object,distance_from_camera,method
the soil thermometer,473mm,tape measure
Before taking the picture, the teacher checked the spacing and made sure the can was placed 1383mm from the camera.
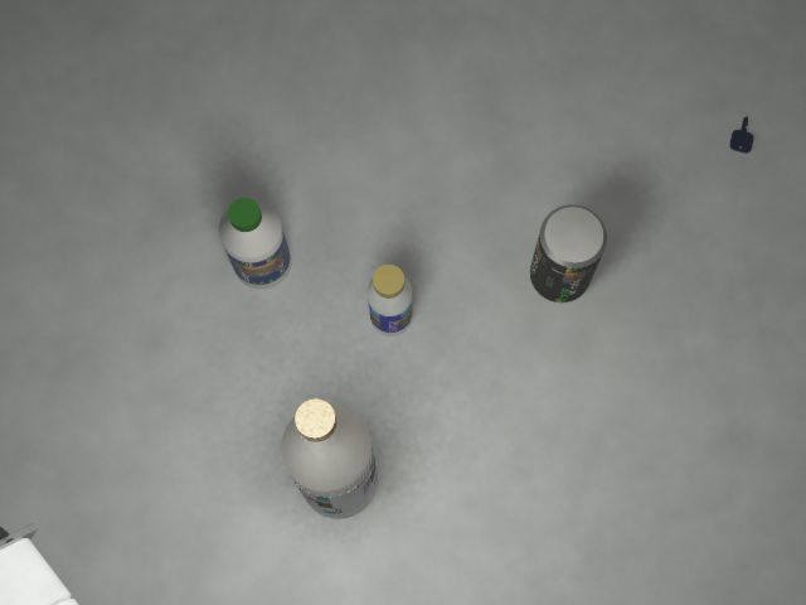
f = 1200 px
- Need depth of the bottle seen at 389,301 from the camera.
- About 1370mm
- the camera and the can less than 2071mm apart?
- Yes
